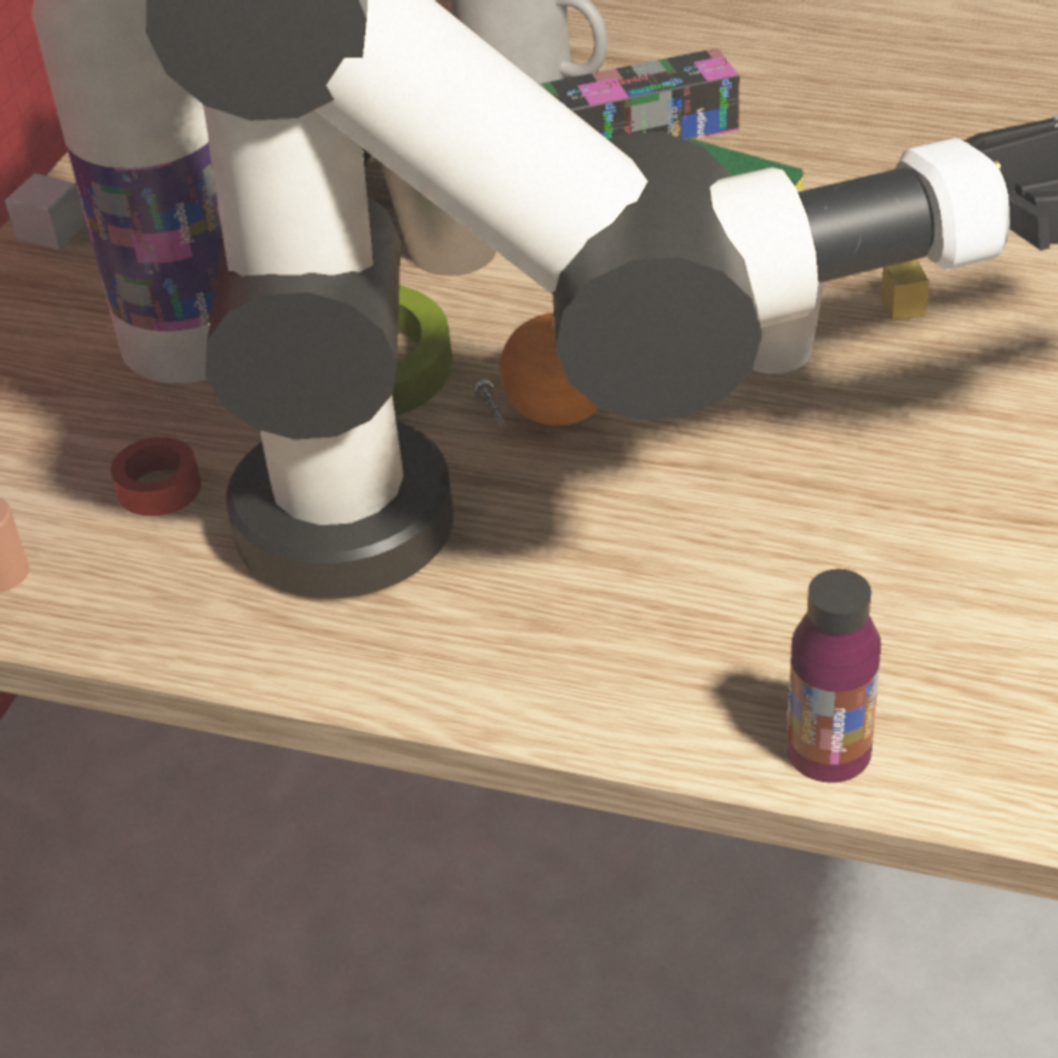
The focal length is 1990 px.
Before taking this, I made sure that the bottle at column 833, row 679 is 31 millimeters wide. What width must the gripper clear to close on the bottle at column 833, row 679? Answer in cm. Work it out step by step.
Physical size = 3.1 cm (from the question)
Answer: 3.1 cm
